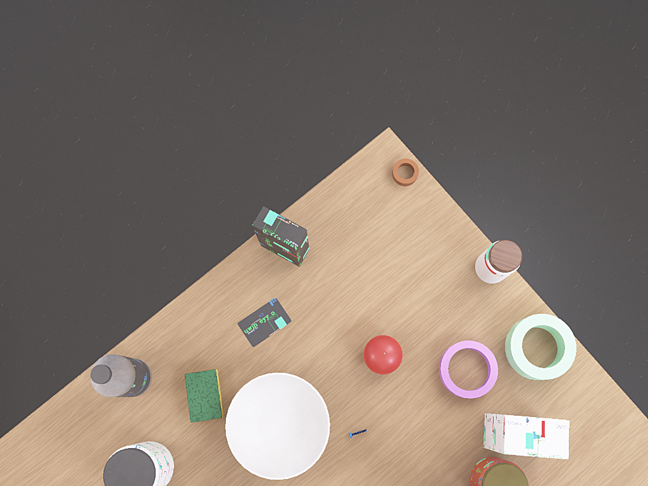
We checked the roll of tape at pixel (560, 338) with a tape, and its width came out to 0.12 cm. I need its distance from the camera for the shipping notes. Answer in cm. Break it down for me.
0.12 cm can't be right, so I'll go by the picture.
True size ≈ 12.3 cm
Edges: (505, 347), (576, 347)
Apparent size = 576 − 505 = 71 px
Focal length ≈ 800 px
Depth = focal length × true size ÷ apparent size = 800 × 12.3 ÷ 71 = 138.6 cm
